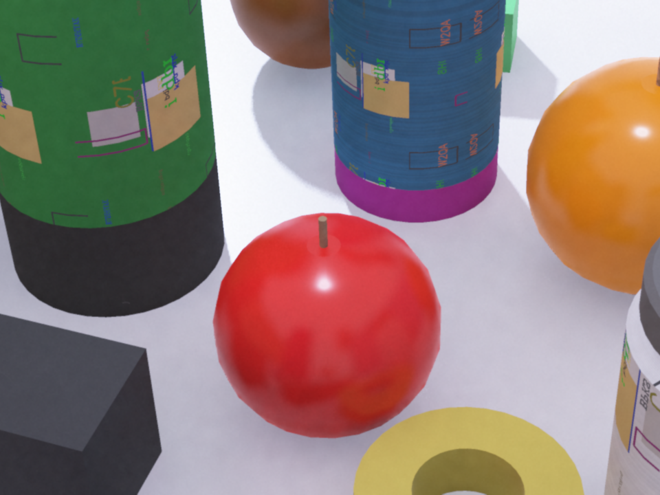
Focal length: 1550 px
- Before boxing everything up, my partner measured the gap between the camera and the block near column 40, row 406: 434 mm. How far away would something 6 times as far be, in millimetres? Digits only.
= 2604
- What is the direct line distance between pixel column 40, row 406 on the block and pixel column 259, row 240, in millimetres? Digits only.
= 82
